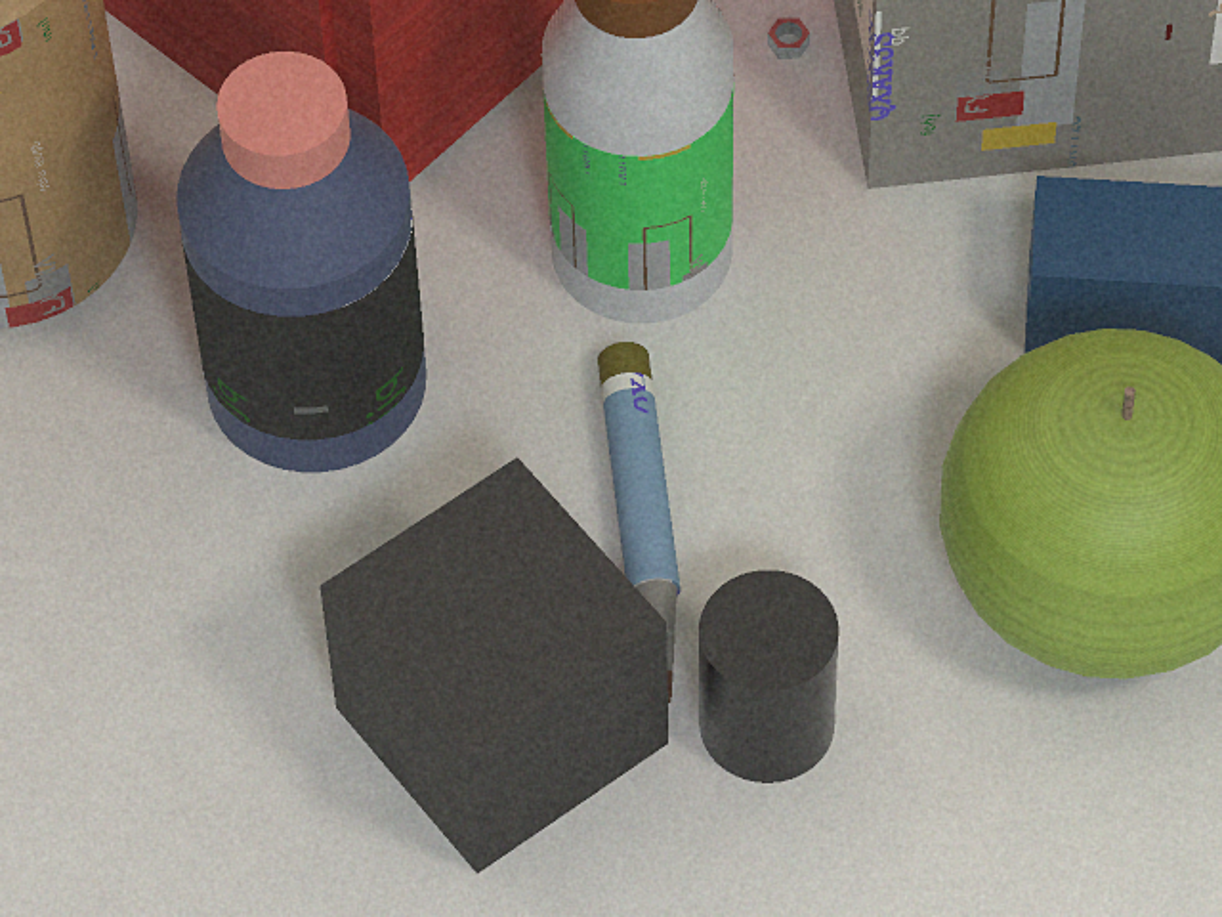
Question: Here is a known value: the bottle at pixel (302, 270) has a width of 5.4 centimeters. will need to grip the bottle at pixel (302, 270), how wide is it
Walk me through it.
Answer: Actual size = 5.4 cm (your figure)
No estimate is needed, so the answer is 5.4 cm.
